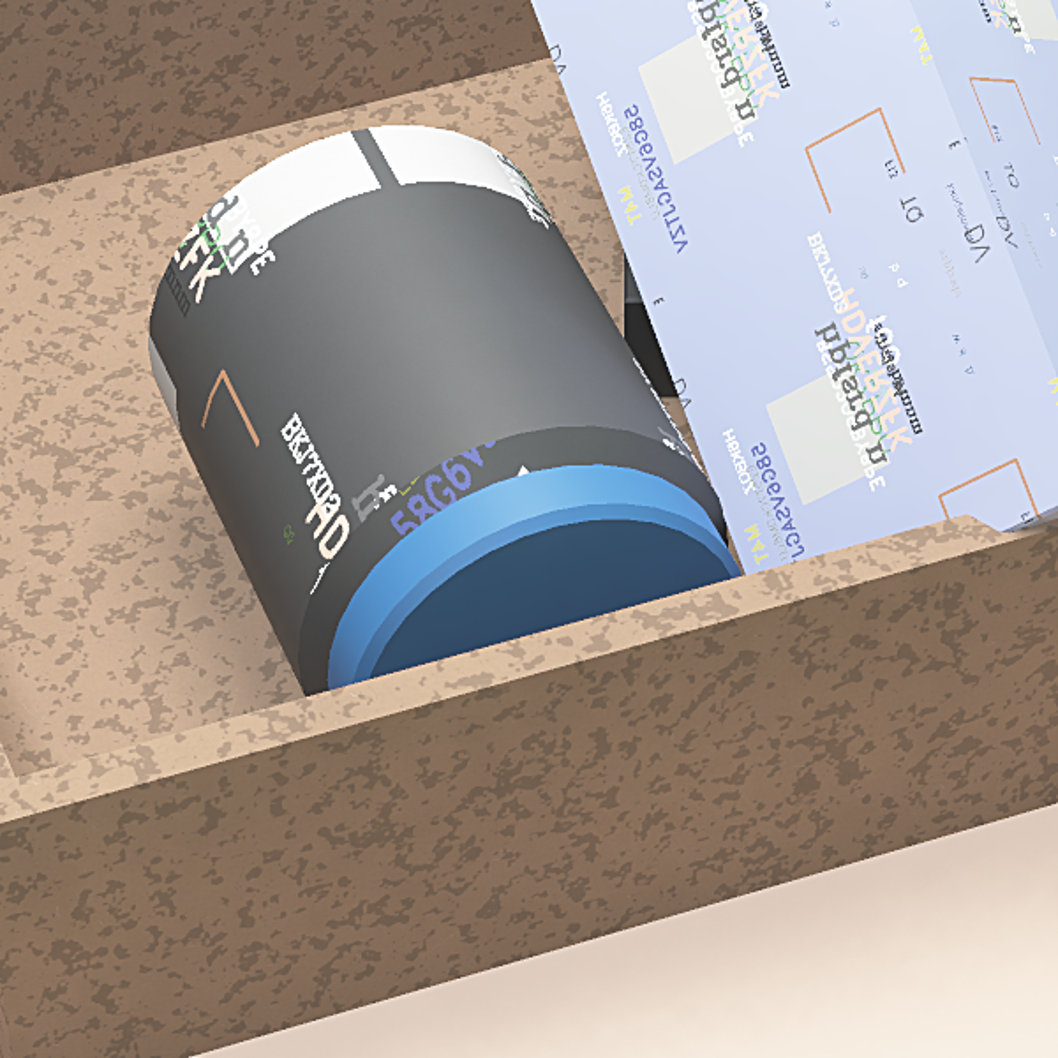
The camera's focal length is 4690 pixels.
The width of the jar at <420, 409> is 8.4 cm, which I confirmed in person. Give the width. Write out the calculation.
Physical size ≈ 8.4 cm (as stated)
Answer: 8.4 cm
